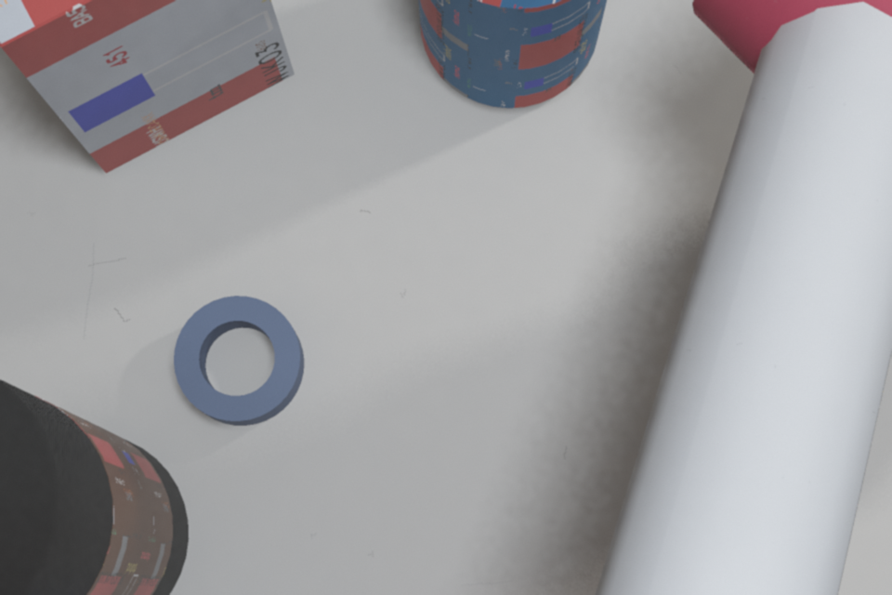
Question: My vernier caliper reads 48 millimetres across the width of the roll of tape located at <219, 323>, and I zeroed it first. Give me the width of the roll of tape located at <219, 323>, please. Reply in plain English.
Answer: It's 48 millimetres.

